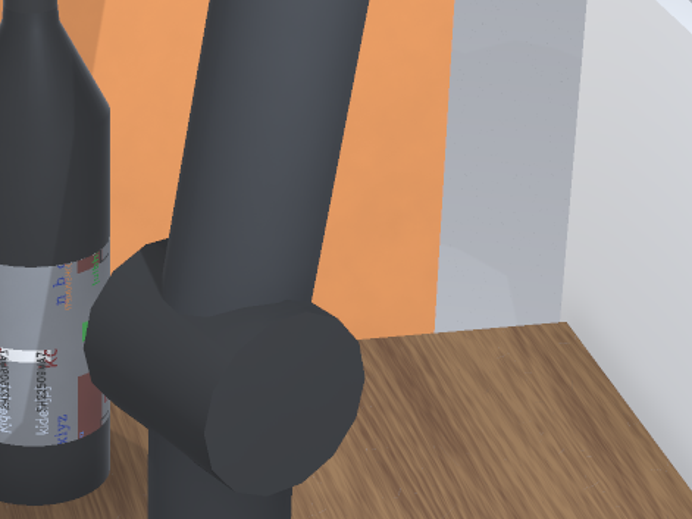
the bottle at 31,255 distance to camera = 1.4 m
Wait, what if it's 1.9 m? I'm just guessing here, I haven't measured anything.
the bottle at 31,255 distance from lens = 1.4 m
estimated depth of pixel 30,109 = 1.4 m
